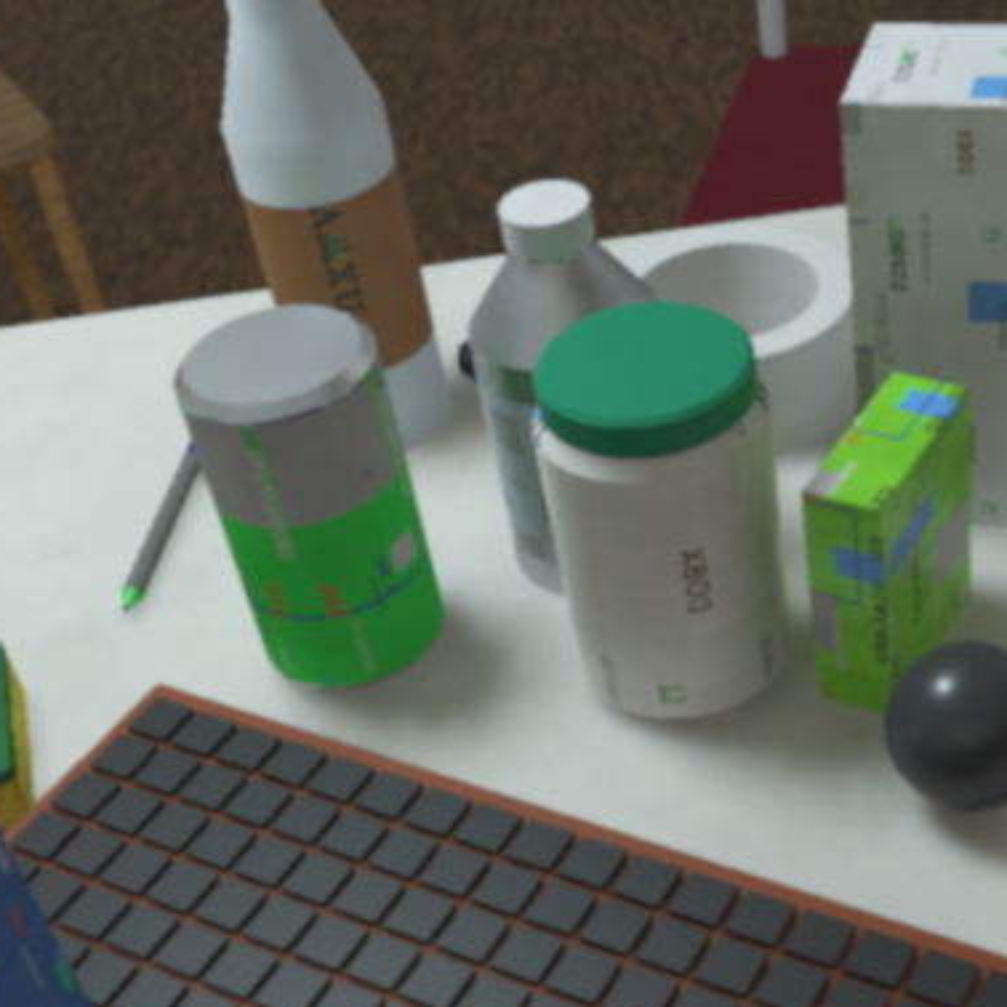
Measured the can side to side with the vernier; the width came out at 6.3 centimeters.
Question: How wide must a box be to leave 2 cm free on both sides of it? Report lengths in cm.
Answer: 10.3 cm

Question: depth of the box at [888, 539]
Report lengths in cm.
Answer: about 57.2 cm

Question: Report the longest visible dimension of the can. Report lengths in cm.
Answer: about 13.2 cm

